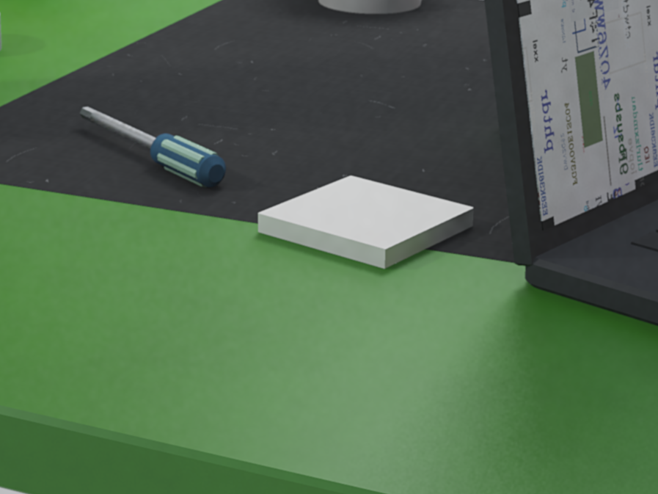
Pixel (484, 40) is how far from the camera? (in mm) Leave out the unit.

1018

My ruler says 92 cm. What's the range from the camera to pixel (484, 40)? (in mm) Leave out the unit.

920

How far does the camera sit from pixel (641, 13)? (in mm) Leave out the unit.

635

